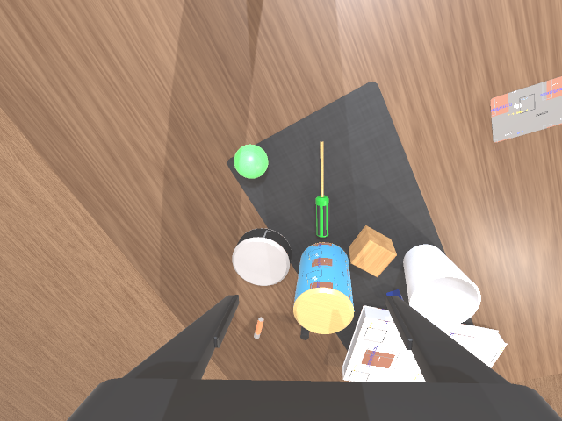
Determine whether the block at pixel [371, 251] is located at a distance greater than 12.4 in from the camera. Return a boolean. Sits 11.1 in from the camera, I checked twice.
False
